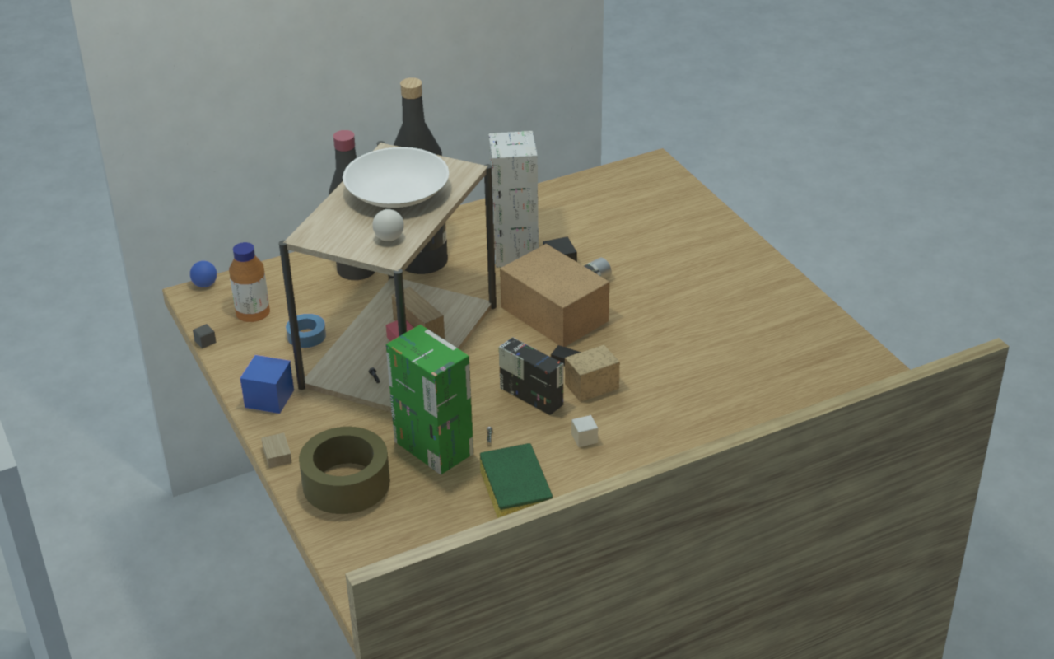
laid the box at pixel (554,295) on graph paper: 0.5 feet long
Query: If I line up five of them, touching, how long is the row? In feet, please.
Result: 2.5
